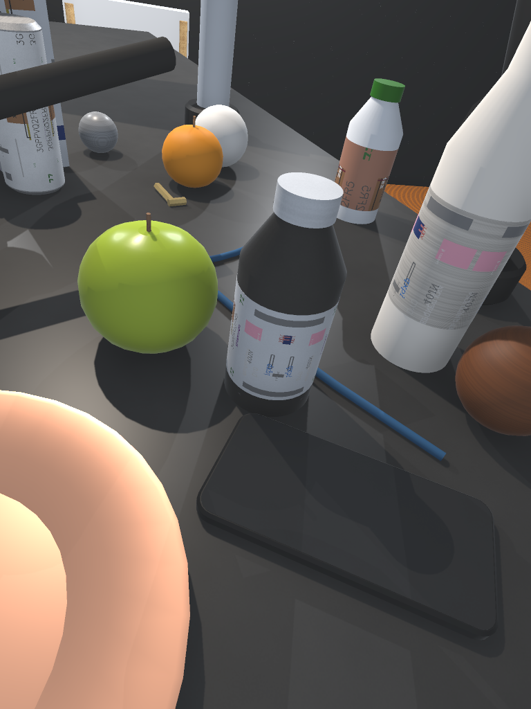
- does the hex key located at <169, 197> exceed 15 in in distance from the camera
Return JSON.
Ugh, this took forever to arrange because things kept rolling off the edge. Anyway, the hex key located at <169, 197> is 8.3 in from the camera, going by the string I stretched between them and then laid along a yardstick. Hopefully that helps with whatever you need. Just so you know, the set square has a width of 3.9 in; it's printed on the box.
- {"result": false}
